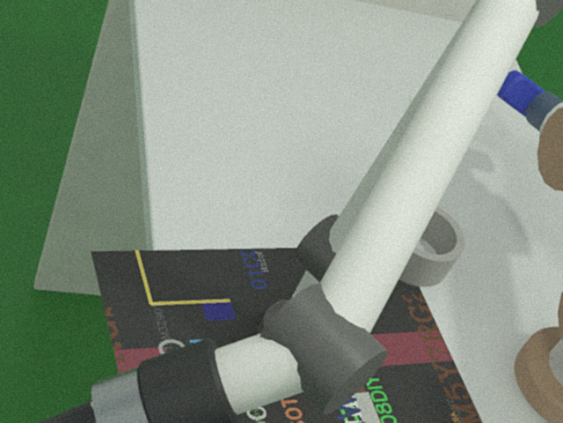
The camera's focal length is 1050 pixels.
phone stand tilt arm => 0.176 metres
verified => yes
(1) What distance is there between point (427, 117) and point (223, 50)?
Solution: approximately 0.722 metres
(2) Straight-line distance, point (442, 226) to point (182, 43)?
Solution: approximately 0.436 metres
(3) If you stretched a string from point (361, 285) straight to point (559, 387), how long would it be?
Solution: approximately 0.54 metres
